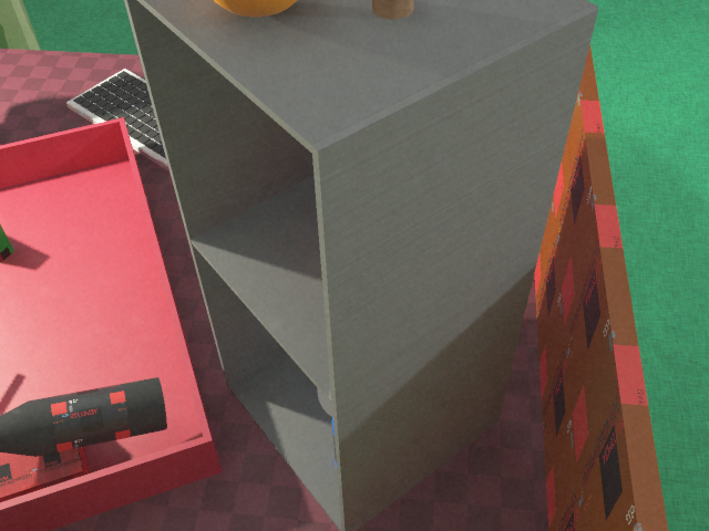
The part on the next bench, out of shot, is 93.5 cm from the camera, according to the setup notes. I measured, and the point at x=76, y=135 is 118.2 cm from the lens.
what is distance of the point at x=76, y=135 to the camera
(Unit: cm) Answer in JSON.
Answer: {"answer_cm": 118.2}
